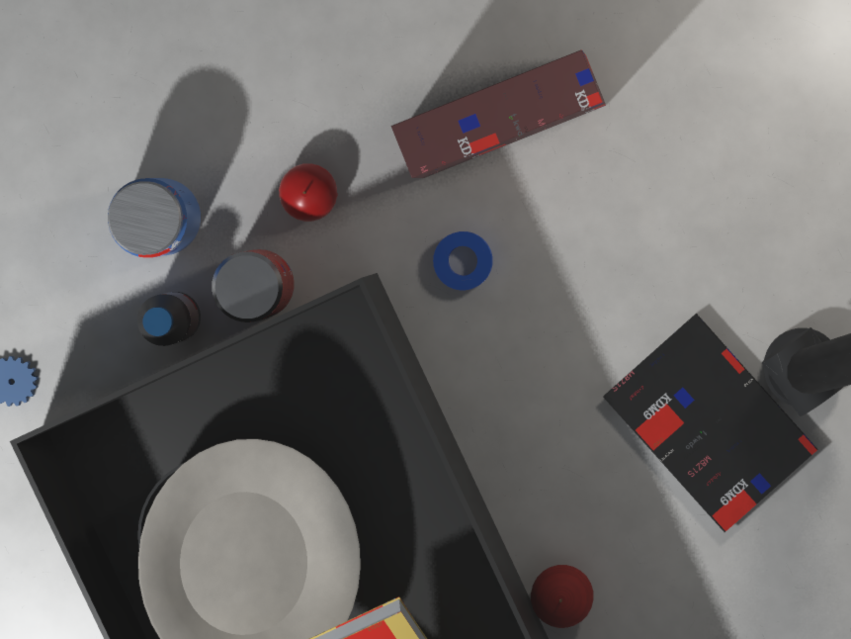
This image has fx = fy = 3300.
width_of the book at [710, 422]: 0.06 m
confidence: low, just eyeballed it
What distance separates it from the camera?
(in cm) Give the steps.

True size ≈ 13.4 cm
Opposite edges: (663, 464), (756, 381)
Size in pixels = √((756 − 663)² + (464 − 381)²) = 125 px
Depth = focal length × true size ÷ size in pixels = 3300 × 13.4 ÷ 125 = 353.8 cm
